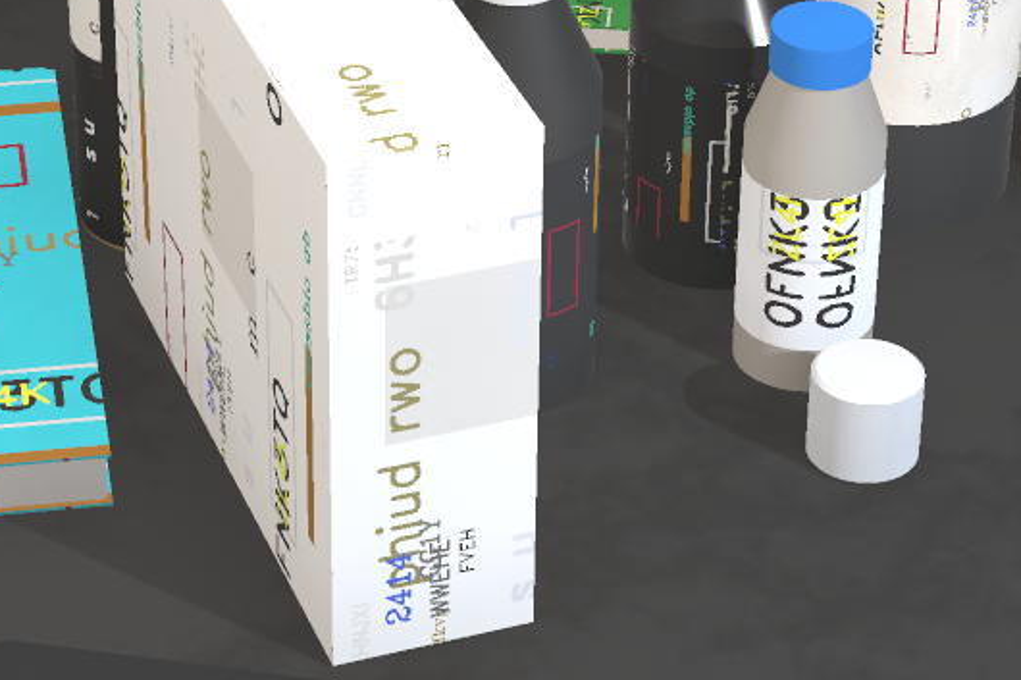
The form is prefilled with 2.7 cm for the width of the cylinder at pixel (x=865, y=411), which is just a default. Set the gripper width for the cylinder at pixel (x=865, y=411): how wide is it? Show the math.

Distance: about 116.3 cm
Endpoints: (810, 407), (921, 415)
Size in the image = sqrt((921 - 810)^2 + (415 - 407)^2) = 111 px
Focal length: about 4000 px
Physical size = distance * size in the image / focal length = 116.3 * 111 / 4000 = 3.2 cm
